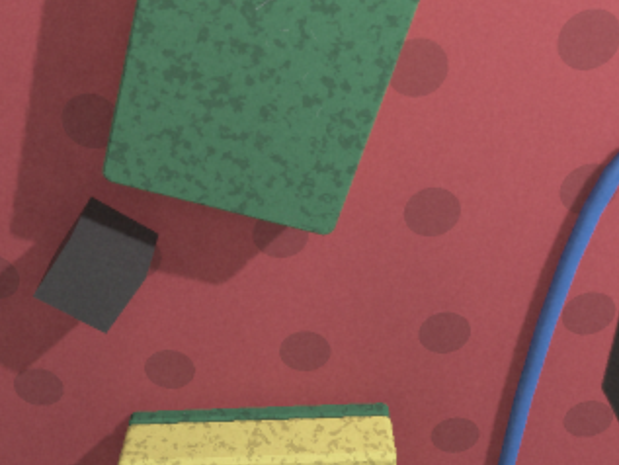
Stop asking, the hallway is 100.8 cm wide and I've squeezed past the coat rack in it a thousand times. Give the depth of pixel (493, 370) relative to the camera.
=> The depth is 29.3 cm.
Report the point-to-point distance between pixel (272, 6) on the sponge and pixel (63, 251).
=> Looks like 10.1 cm.
